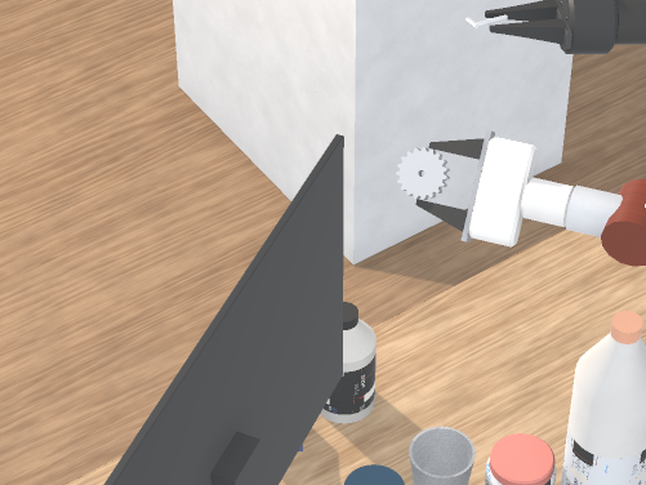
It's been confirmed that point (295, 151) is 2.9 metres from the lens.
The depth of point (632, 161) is 3.05 metres.
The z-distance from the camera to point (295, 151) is 2.9 metres.
